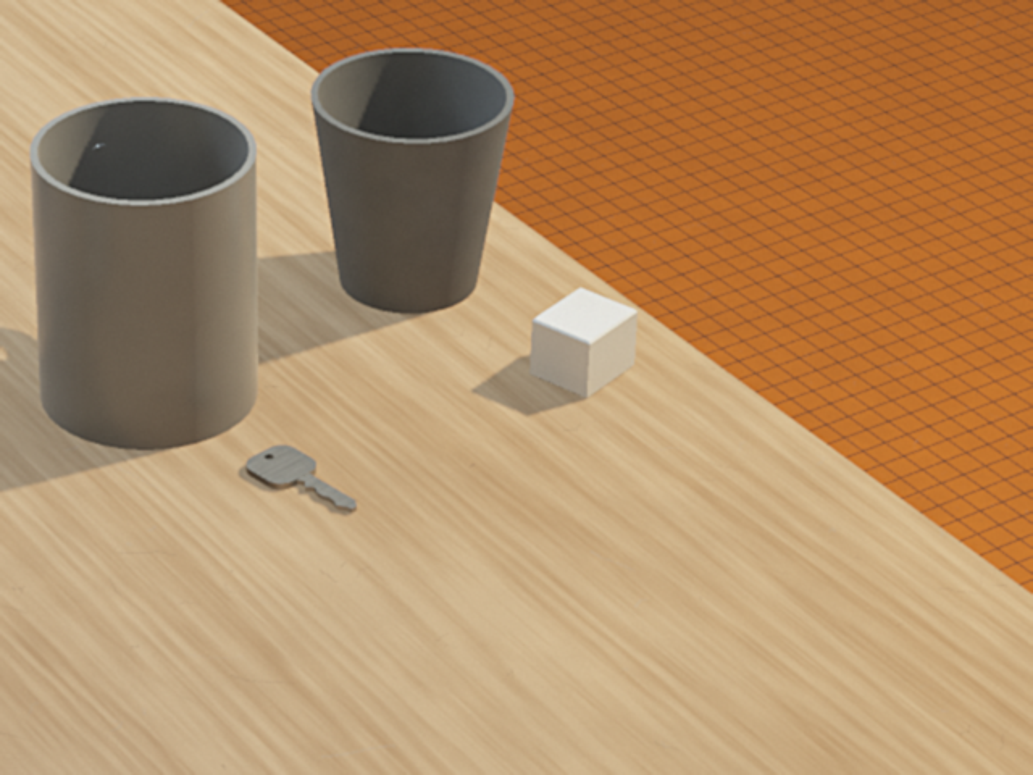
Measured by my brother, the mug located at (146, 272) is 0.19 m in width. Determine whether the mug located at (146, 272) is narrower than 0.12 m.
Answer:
No.
